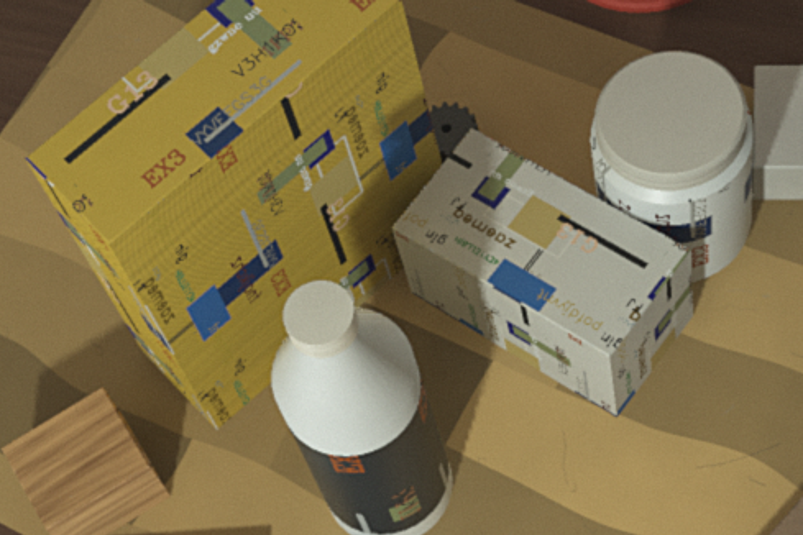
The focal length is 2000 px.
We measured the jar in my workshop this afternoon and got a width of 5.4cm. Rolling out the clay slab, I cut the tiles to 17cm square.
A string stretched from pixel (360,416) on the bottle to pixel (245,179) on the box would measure 8.8cm.
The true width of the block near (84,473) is 4.4cm.
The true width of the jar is 5.4cm.
